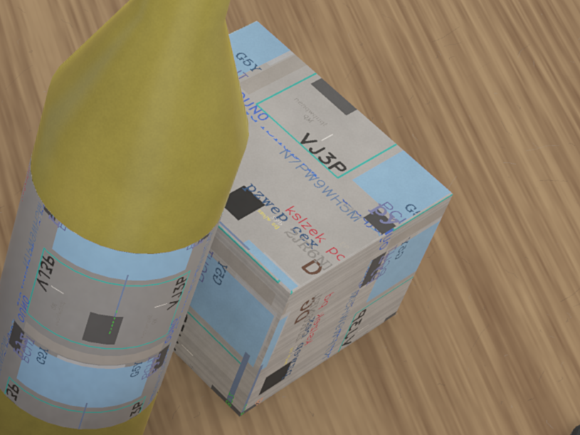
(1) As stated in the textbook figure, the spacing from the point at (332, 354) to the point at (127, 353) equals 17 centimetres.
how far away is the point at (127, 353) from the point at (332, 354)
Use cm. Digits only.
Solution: 17
